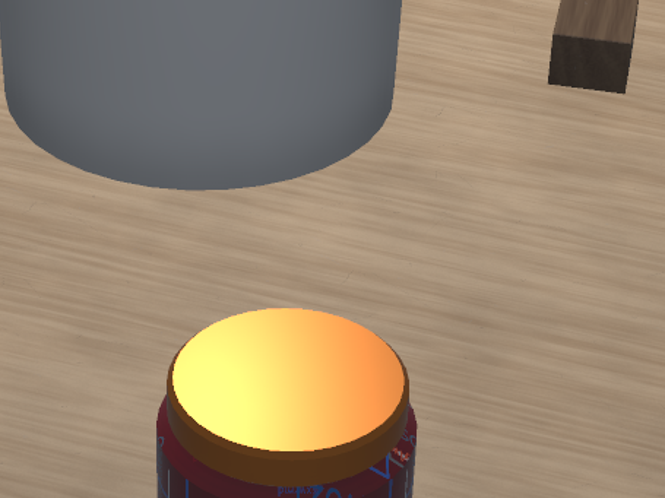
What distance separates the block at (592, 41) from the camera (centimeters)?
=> Roughly 107.5 cm.
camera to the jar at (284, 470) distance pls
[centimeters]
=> Roughly 69.2 cm.
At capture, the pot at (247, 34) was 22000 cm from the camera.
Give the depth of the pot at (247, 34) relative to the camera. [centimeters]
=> Roughly 95.6 cm. The 22000 cm figure must have the wrong number or unit.
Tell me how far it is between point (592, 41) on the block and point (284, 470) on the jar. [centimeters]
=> Roughly 44.5 cm.
